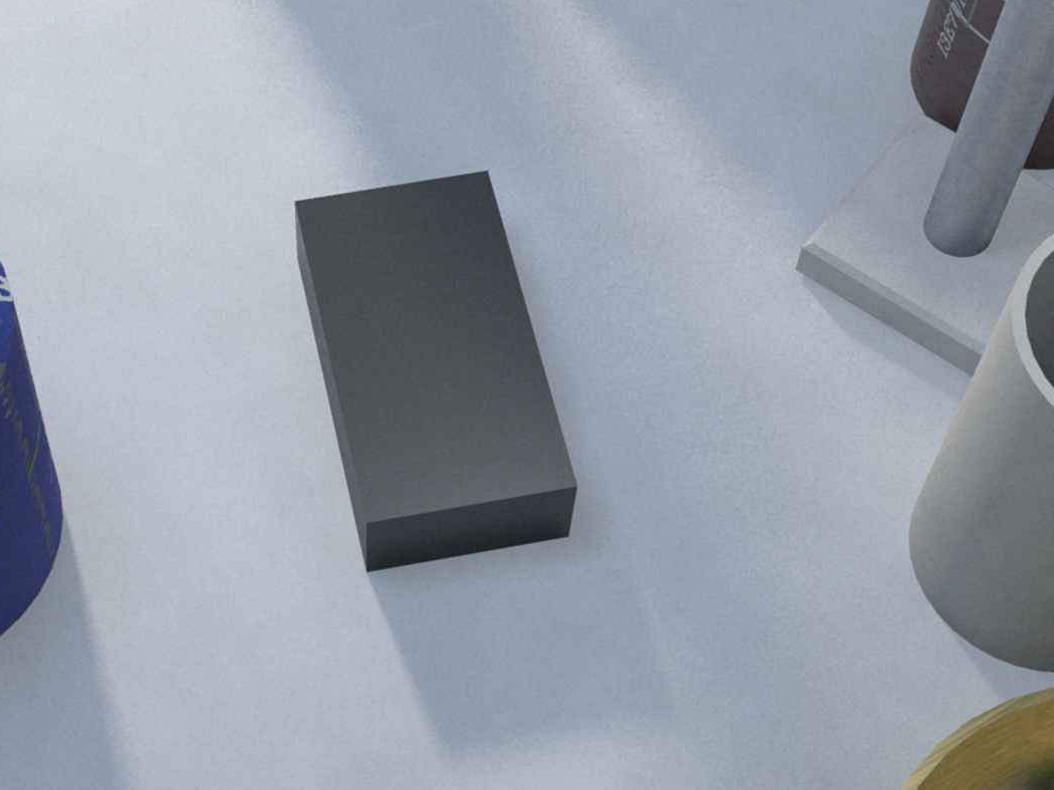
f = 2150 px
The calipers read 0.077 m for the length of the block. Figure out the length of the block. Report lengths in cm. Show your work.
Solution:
True size ≈ 7.7 cm (your figure)
There's nothing to calculate: the length is 7.7 cm.
